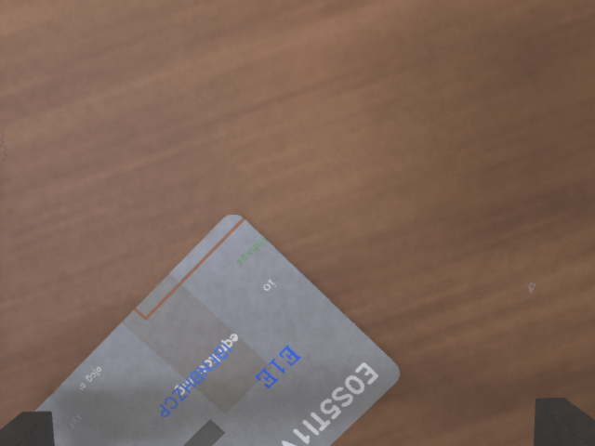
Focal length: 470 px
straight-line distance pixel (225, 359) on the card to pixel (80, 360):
3.2 cm
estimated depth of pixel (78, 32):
9.4 cm
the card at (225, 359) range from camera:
10.4 cm
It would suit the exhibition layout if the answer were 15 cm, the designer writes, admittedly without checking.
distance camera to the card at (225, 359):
10.4 cm
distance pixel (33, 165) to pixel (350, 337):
7.7 cm
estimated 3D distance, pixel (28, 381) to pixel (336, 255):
7.4 cm
